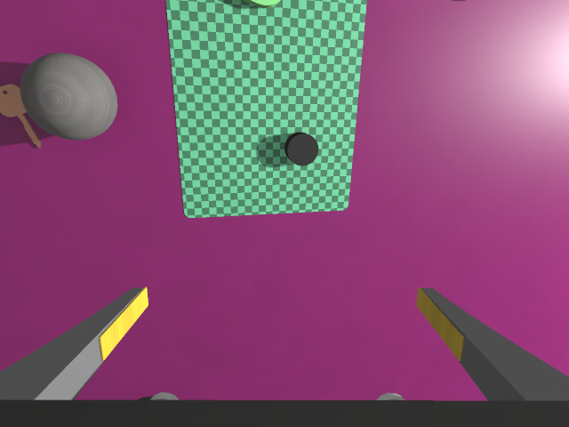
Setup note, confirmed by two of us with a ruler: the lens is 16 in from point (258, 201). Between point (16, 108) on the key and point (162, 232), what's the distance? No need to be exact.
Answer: It comes to 7 in.
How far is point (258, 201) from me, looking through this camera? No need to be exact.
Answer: 16 in from the camera.
